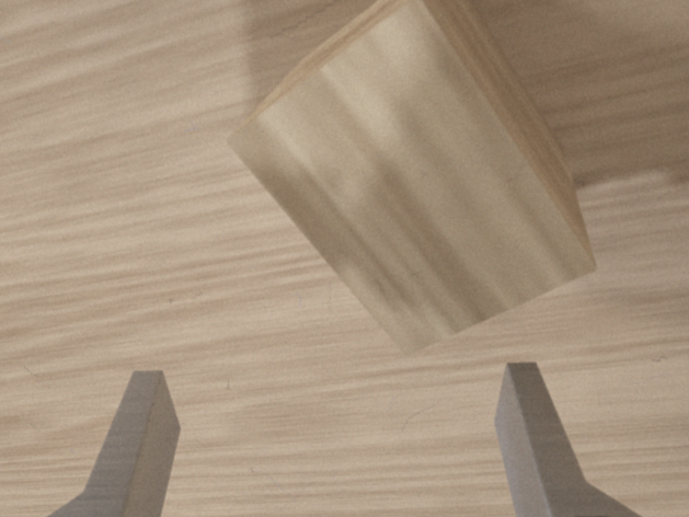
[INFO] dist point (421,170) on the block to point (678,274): 11 cm.
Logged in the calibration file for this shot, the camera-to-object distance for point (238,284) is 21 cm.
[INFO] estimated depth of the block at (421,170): 11 cm.
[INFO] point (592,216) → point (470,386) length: 7 cm.
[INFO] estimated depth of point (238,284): 21 cm.
